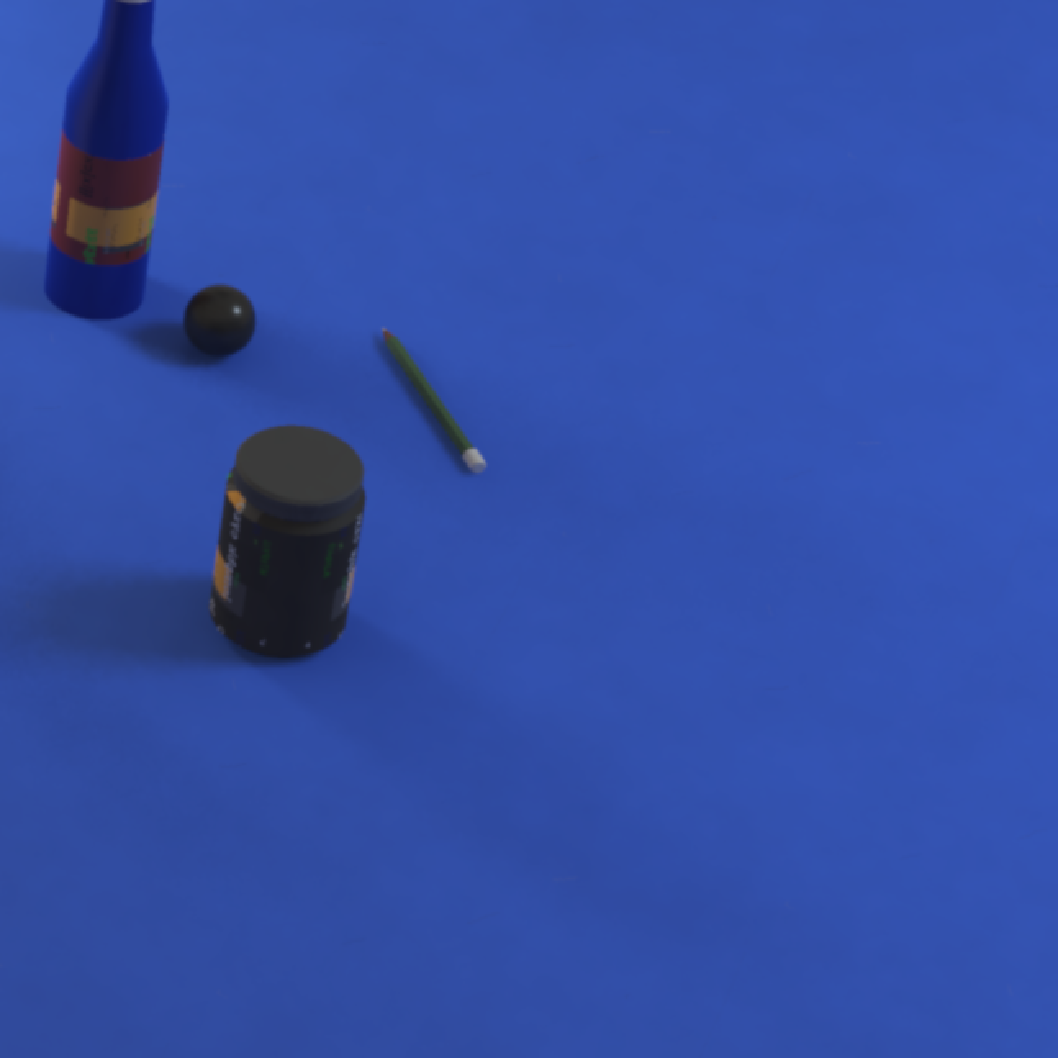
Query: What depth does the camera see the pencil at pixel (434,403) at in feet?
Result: Close to 11.8 feet.
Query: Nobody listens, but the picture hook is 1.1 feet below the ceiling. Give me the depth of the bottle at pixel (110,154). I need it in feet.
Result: Close to 11.7 feet.
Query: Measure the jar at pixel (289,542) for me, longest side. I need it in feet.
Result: Roughly 0.4 feet at its longest.
